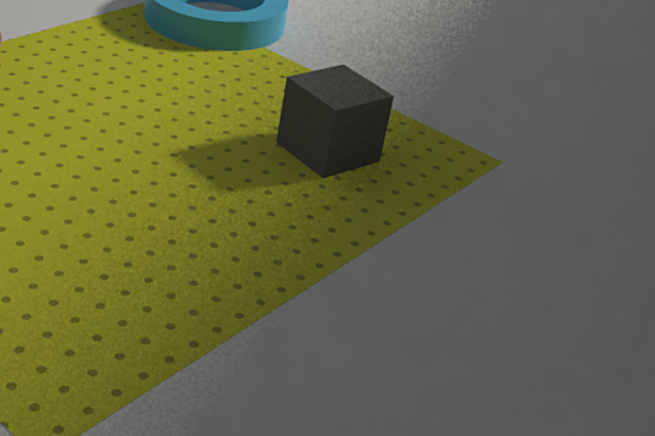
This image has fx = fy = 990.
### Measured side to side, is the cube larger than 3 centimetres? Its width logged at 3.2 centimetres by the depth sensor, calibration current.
Yes

